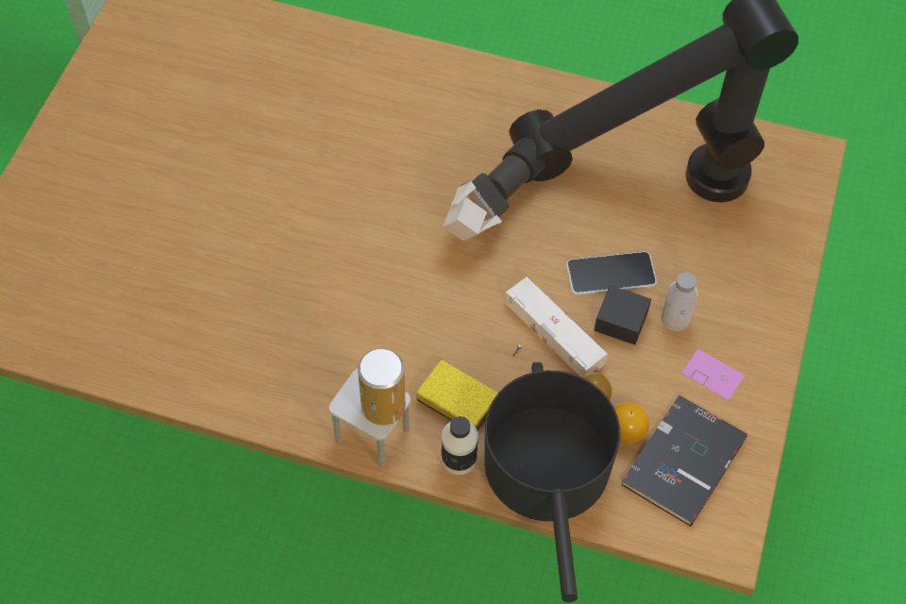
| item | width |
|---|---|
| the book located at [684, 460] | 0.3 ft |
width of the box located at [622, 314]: 0.2 ft
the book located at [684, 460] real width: 0.3 ft
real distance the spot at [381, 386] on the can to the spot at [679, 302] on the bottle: 1.3 ft
